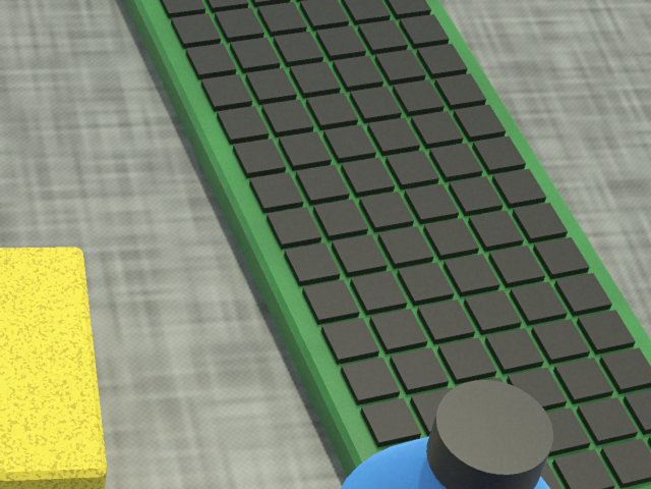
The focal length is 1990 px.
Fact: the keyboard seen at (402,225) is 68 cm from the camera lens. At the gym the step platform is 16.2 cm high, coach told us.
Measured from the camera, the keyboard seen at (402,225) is 68 cm away.
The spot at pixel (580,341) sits 65.3 cm from the camera.
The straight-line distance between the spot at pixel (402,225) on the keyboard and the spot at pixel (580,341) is 7.4 cm.
